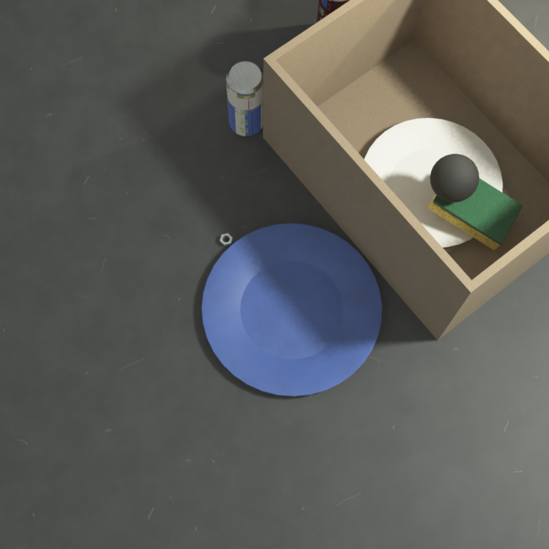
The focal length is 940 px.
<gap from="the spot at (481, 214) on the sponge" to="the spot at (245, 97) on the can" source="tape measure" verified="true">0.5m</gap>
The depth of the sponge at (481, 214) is 1.8m.
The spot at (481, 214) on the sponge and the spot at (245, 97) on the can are 0.5m apart.
